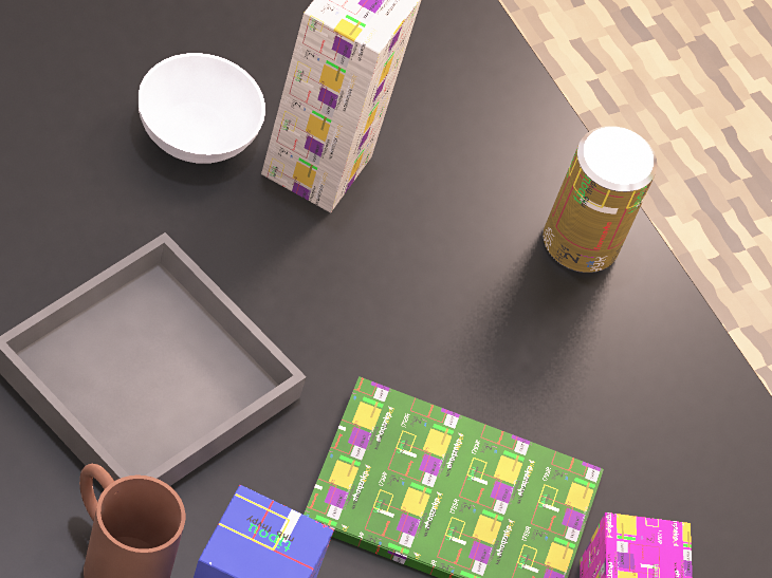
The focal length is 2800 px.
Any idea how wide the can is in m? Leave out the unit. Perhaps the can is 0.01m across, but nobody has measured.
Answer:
0.07
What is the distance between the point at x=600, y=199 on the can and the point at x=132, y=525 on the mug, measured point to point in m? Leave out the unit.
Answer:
0.47
